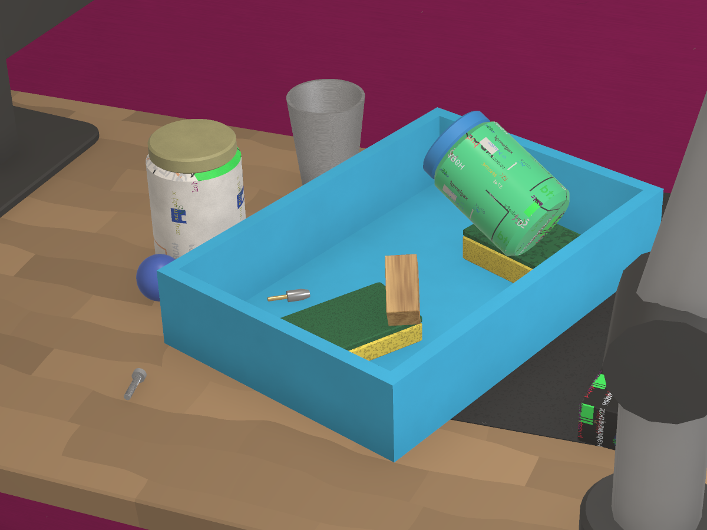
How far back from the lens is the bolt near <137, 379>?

143.2 centimeters.

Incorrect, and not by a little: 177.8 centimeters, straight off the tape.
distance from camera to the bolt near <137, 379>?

177.8 centimeters.

